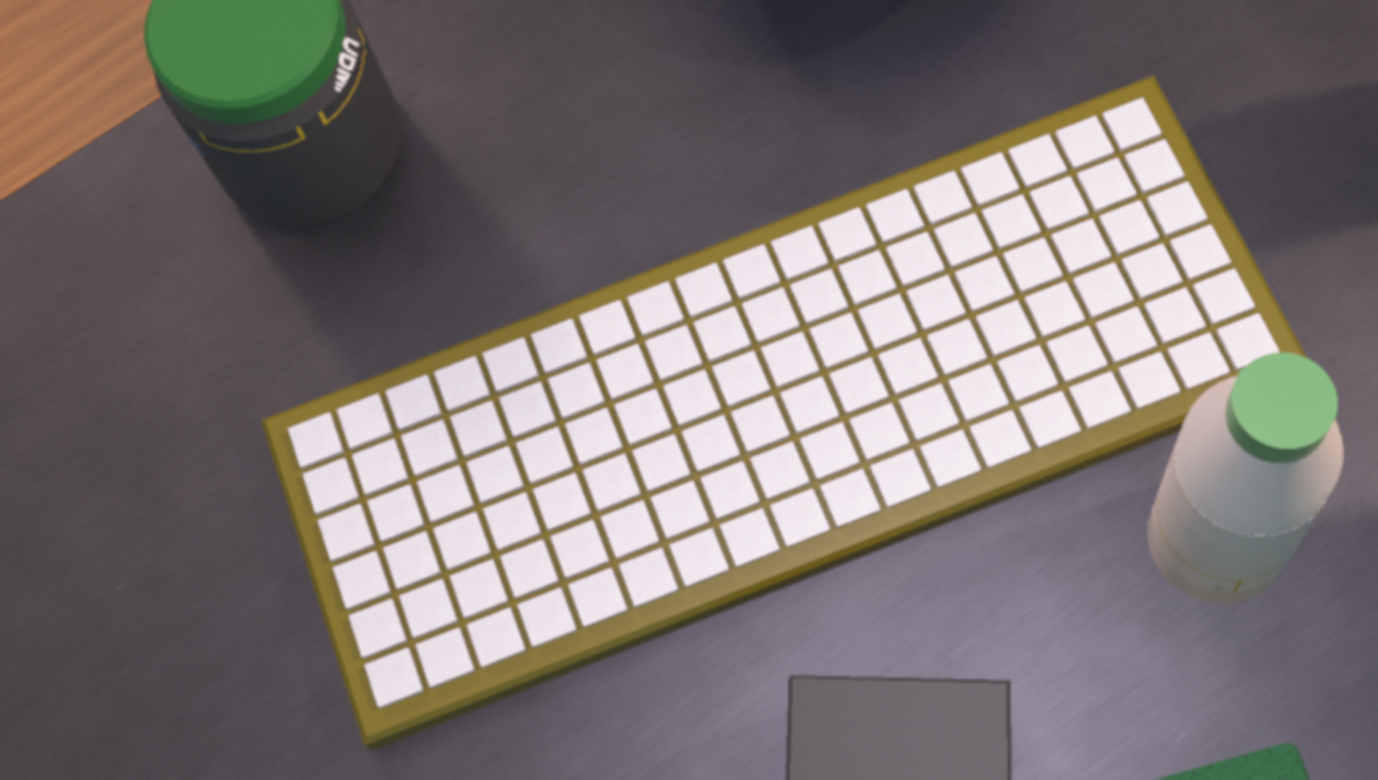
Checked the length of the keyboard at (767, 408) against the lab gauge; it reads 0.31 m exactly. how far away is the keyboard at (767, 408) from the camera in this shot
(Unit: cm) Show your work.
Physical size = 31.0 cm, as given
Edge pixels: (314, 586), (1235, 227)
Apparent size = √((1235 − 314)² + (586 − 227)²) = 988 px
Focal length ≈ 2060 px
Depth = focal length × physical size ÷ apparent size = 2060 × 31.0 ÷ 988 = 64.6 cm
